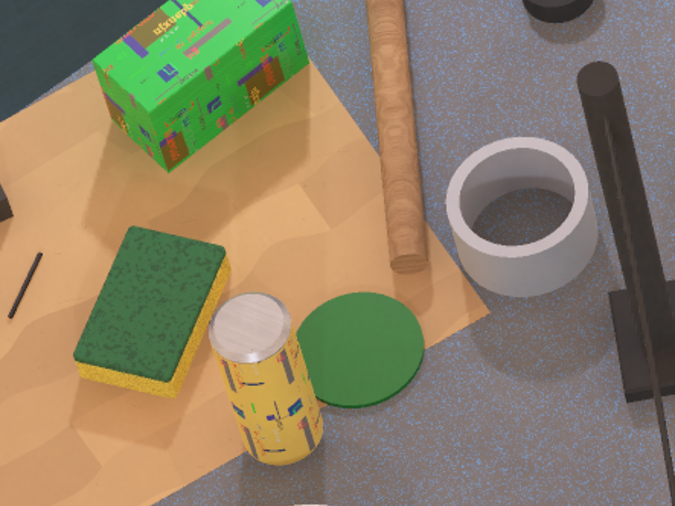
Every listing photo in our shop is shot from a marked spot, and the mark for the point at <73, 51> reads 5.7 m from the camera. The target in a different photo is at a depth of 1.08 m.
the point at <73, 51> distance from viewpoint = 5.7 m
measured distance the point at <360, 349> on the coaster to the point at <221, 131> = 0.21 m
